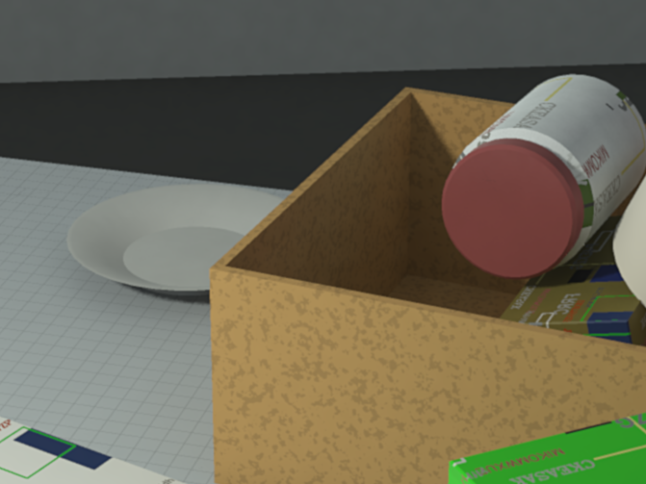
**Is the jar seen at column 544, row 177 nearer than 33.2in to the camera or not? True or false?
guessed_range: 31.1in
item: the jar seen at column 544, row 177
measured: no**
false

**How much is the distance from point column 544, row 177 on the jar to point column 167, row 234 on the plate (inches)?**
13.8in

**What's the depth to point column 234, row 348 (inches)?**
40.6in

